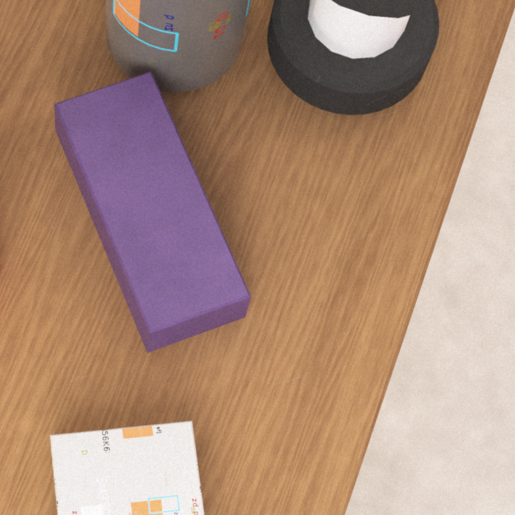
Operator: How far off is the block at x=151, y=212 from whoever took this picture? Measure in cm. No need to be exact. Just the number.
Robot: 87
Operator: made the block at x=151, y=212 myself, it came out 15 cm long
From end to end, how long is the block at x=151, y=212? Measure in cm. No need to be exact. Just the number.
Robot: 15
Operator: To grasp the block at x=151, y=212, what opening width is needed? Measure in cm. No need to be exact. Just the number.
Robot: 6
